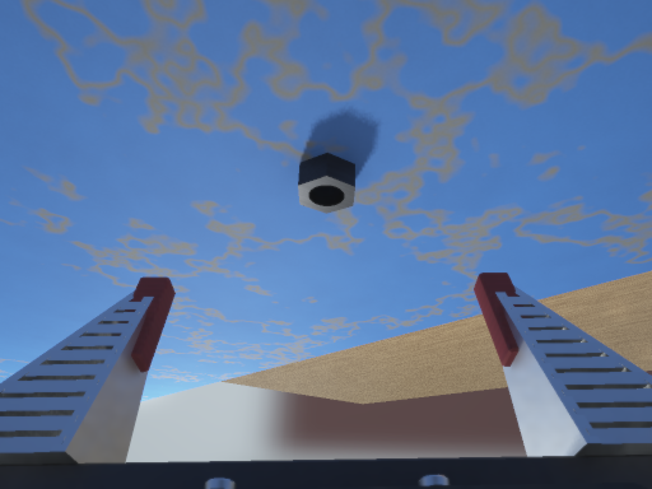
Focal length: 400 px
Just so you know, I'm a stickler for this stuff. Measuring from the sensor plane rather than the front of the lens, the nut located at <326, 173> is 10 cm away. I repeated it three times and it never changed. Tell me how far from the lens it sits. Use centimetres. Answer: 10 cm
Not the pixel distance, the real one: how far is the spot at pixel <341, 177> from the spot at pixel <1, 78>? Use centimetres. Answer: approx. 8 cm
